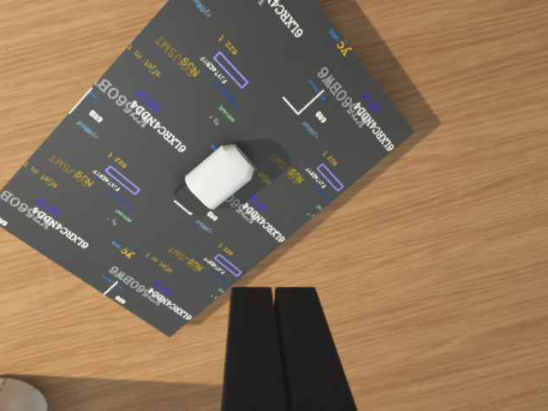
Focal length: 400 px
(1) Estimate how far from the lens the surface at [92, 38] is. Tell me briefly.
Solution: Looks like 0.227 m.
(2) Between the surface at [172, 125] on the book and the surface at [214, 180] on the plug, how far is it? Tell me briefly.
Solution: Somewhere around 0.043 m.
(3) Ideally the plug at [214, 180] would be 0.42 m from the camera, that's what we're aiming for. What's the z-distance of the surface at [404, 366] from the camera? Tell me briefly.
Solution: Roughly 0.4 m from the viewpoint.
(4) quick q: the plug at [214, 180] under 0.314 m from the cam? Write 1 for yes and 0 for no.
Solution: 1
